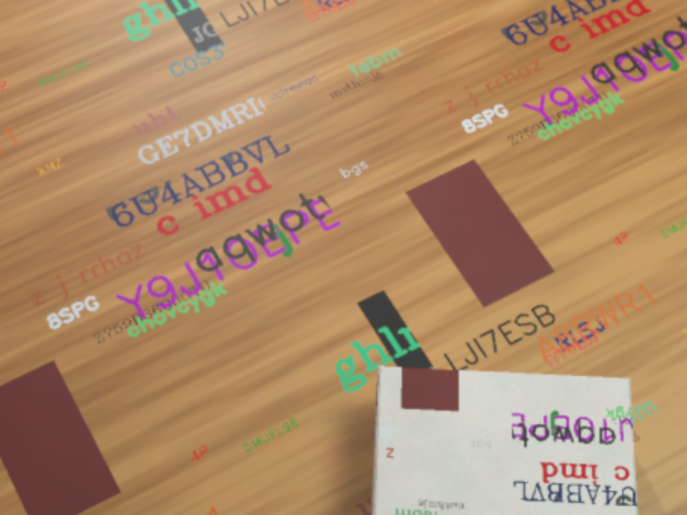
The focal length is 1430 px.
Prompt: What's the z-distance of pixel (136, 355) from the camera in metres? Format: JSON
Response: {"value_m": 0.49}

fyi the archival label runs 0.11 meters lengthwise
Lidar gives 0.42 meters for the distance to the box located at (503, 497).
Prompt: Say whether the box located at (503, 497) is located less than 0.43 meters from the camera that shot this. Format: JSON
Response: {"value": true}

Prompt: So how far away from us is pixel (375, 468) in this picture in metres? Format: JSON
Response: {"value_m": 0.42}

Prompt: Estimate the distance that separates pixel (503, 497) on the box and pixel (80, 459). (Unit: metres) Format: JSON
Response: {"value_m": 0.13}

